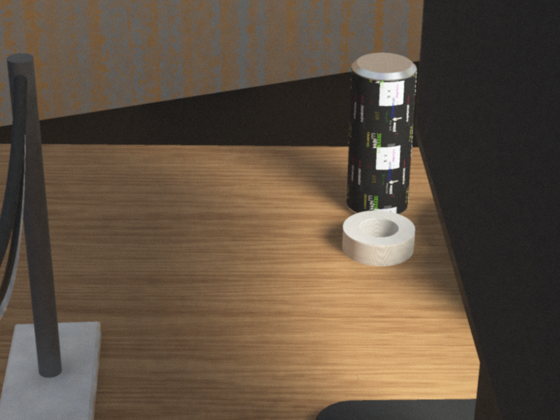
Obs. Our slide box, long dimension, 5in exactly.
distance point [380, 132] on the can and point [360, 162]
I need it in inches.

1.3

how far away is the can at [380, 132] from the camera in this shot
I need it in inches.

40.6

